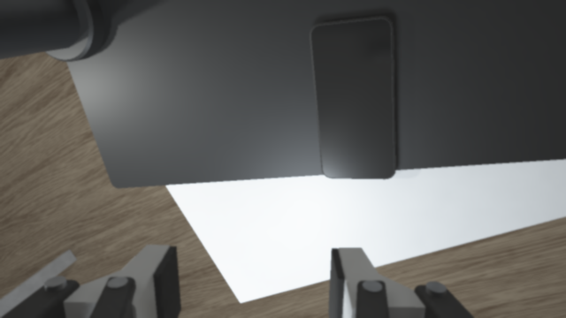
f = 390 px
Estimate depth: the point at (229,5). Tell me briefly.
Depth: 14.8 inches.

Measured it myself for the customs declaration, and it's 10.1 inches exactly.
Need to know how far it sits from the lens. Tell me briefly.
The camera is 10.1 inches from the point at (229,5).

